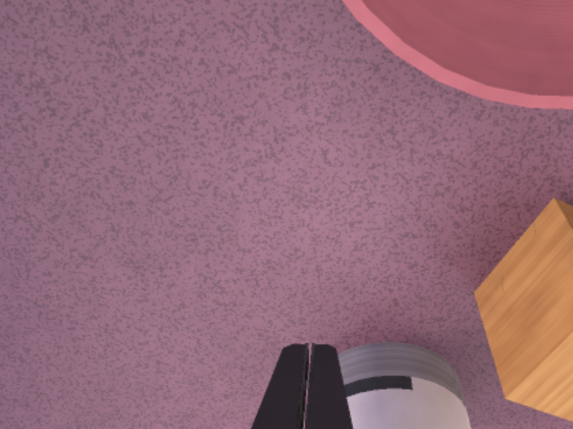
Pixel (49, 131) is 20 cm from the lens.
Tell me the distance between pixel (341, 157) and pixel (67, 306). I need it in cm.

13 cm

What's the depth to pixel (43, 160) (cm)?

21 cm

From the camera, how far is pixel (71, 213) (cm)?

22 cm

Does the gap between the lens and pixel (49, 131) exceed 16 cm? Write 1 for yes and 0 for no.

1

